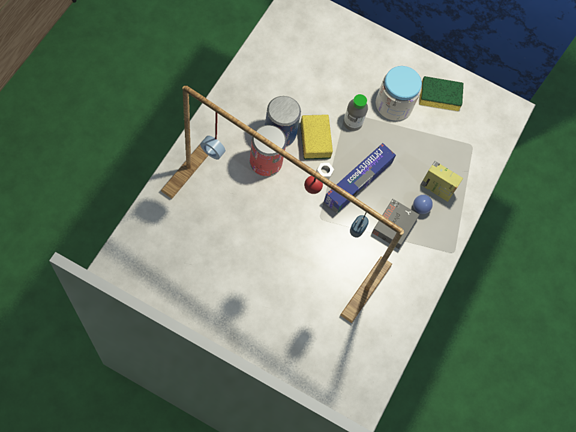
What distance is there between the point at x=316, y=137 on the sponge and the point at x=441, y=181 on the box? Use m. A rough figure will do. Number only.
0.3
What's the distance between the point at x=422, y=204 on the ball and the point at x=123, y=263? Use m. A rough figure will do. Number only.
0.7
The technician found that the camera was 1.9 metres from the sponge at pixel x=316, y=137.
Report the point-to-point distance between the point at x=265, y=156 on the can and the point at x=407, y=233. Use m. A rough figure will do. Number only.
0.4
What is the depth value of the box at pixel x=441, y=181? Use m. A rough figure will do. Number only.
1.9
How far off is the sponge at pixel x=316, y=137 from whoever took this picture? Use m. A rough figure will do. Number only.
1.9
